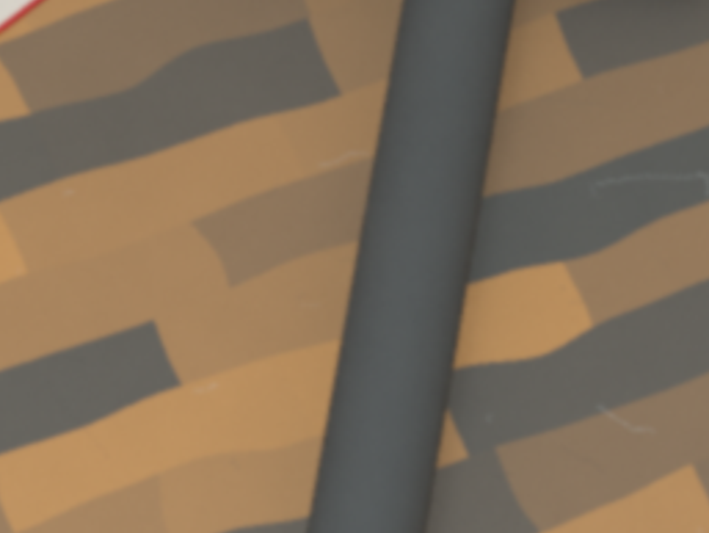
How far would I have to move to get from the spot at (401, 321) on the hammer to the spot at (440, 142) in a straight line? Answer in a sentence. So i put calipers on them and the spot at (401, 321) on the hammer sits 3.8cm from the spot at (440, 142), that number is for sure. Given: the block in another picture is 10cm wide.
A straight line from the spot at (401, 321) on the hammer to the spot at (440, 142) would be 3.8cm long.
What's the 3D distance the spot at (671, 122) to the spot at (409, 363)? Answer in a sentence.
Measured point to point, the spot at (671, 122) and the spot at (409, 363) are 8.2cm apart.
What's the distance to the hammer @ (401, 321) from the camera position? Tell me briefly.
The hammer @ (401, 321) is at a depth of 97cm.
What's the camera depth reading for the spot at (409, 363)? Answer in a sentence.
The spot at (409, 363) has a depth from the camera of 96.6cm.
